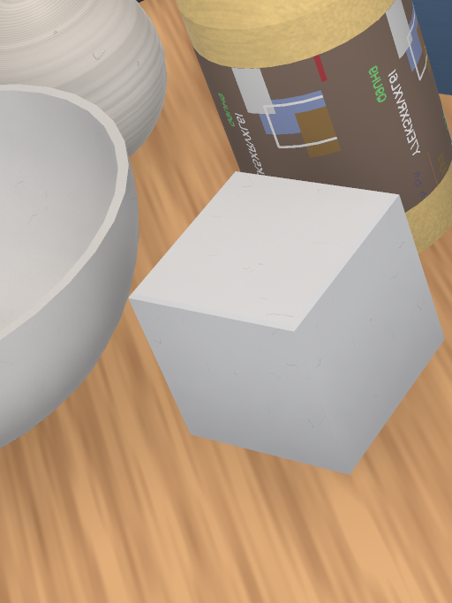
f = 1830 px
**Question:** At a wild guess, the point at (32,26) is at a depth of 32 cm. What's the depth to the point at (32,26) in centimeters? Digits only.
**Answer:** 54.9

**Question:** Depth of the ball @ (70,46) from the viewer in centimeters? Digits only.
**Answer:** 54.8

